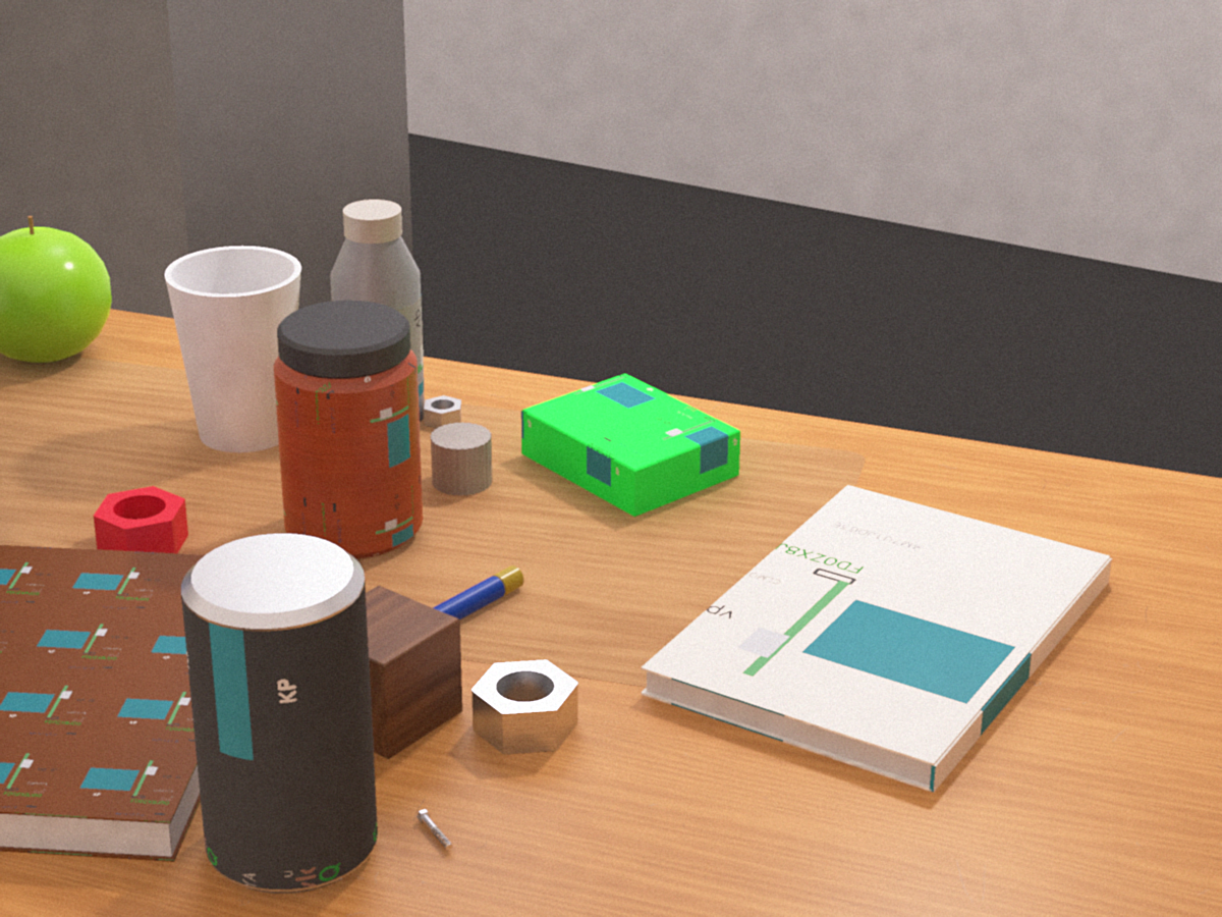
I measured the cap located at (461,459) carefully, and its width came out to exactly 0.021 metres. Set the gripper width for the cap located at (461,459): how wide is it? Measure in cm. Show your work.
Physical size ≈ 2.1 cm, as given
There's nothing to calculate: the width is 2.1 cm.
